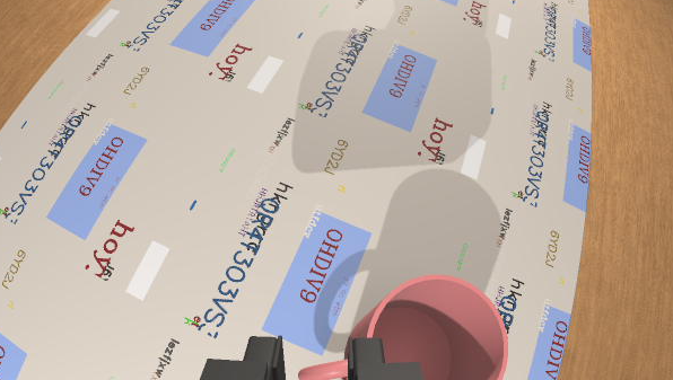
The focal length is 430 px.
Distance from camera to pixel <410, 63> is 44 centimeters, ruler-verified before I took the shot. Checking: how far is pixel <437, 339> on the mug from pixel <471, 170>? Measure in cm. Straight line: 16 centimeters.
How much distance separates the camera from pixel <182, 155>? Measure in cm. 36 centimeters.
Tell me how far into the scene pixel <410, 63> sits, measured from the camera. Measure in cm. 44 centimeters from the camera.
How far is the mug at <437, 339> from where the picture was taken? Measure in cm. The depth is 31 centimeters.
